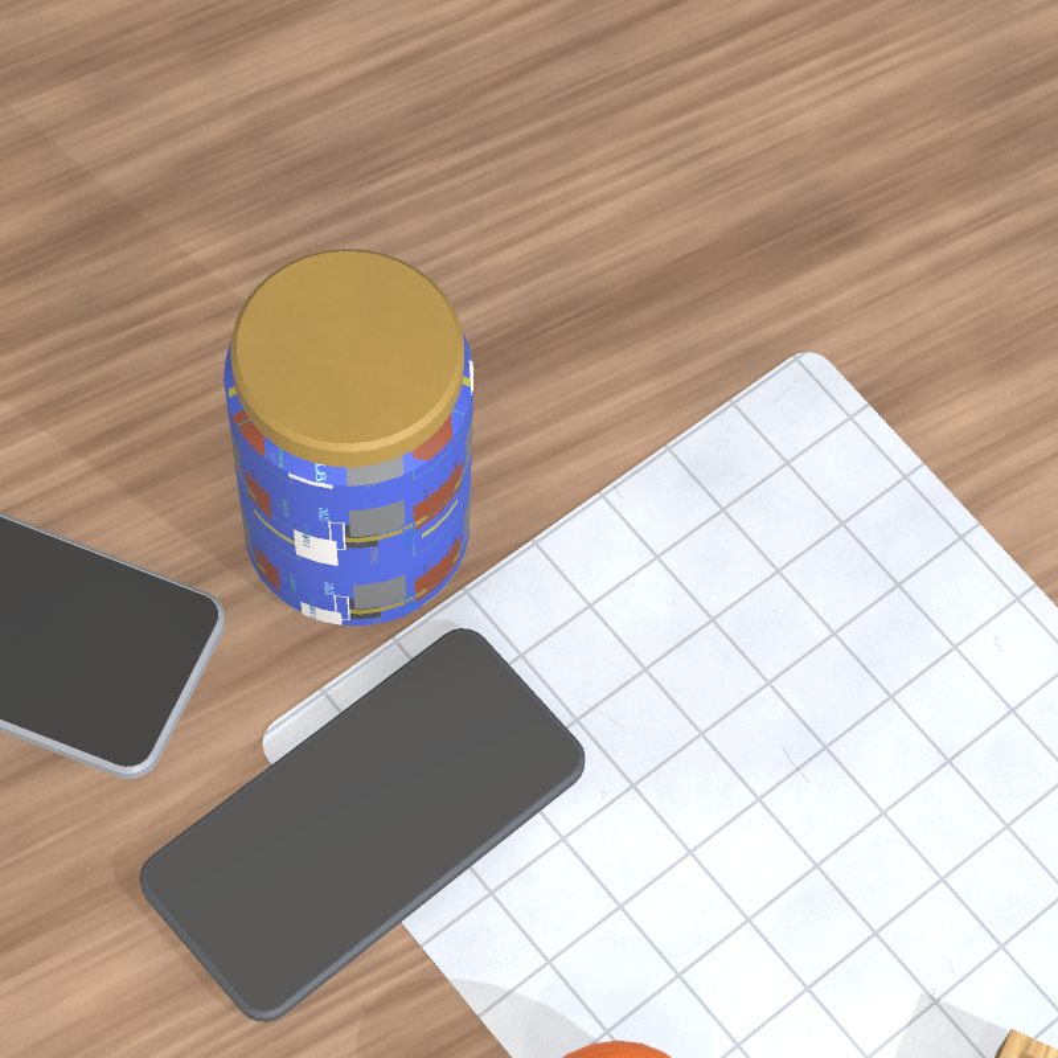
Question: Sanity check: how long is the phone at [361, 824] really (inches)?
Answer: About 5.8 in

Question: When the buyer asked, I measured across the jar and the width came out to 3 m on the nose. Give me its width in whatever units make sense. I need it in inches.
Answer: It looks closer to 3 in, so I'd double-check that 3 m.

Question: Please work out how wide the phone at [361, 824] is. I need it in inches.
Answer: About 2.8 in

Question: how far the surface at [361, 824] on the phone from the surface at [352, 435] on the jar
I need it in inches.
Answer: About 6.1 in

